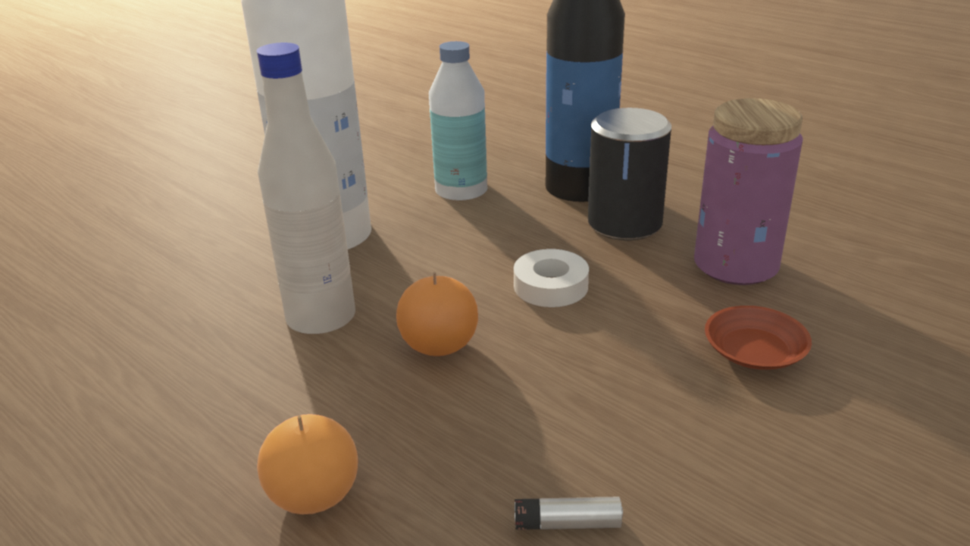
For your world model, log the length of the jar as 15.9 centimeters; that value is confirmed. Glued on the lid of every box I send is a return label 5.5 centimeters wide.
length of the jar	15.9 centimeters
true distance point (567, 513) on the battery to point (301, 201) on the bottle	30.3 centimeters
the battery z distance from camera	51.5 centimeters
